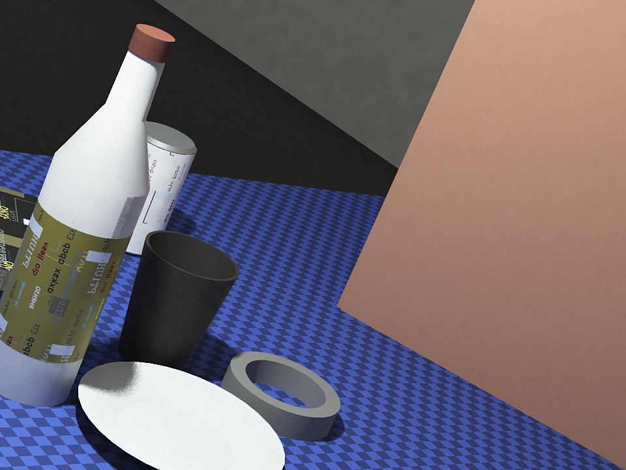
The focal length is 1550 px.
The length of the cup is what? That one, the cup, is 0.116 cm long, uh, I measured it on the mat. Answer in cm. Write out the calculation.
0.116 cm can't be right, so I'll go by the picture.
Depth ≈ 133.0 cm
Opposite edges: (164, 365), (196, 238)
Span in pixels = √((196 − 164)² + (365 − 238)²) = 131 px
Physical span = depth × span in pixels ÷ focal length = 133.0 × 131 ÷ 1550 = 11.2 cm
